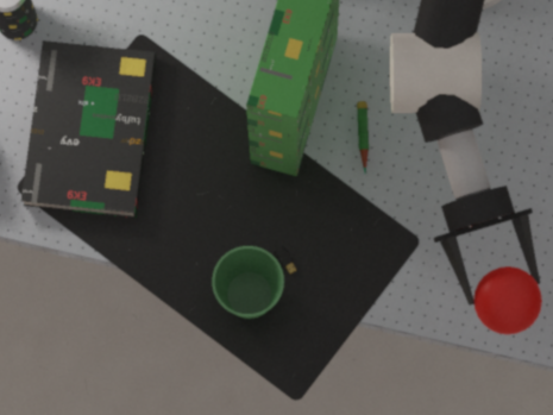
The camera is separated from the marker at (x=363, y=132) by 3m.
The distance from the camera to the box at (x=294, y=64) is 2.7m.
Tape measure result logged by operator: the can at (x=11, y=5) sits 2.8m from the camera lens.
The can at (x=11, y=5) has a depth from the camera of 2.8m.
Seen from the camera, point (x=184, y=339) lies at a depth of 3.5m.
